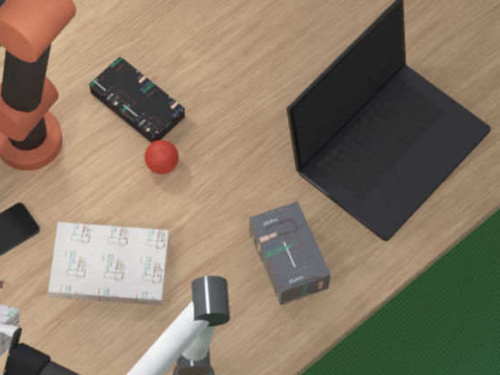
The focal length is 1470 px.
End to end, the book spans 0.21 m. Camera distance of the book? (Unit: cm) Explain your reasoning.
True span ≈ 21.0 cm (from the question)
Edges: (52, 259), (164, 267)
Span in pixels = √((164 − 52)² + (267 − 259)²) = 112 px
Depth = focal length × true span ÷ span in pixels = 1470 × 21.0 ÷ 112 = 275.6 cm
